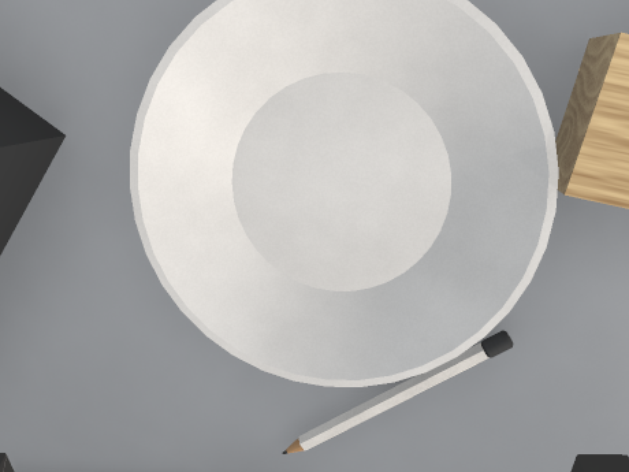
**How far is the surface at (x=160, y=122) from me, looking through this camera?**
20.2 centimetres

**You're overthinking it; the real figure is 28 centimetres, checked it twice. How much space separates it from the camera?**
28 centimetres

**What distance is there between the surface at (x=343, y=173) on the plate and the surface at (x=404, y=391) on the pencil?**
12.6 centimetres

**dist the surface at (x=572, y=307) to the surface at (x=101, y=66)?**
27.6 centimetres

